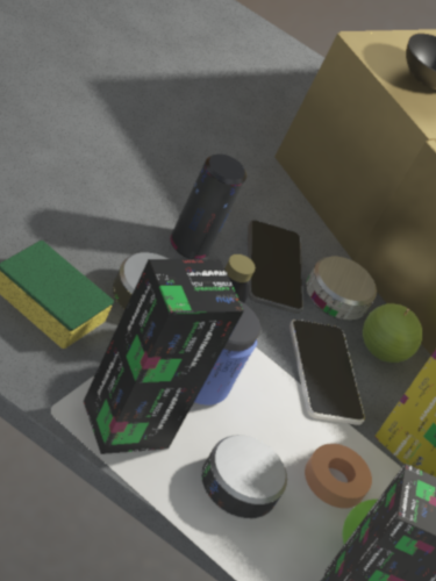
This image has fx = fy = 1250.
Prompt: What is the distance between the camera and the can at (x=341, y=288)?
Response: It's roughly 1.54 metres from the lens.

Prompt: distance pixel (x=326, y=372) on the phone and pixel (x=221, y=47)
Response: Around 0.65 metres.

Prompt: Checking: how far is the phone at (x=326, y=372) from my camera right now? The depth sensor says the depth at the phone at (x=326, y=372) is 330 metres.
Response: That 330 metres doesn't fit this picture. I'd estimate 1.47 metres.

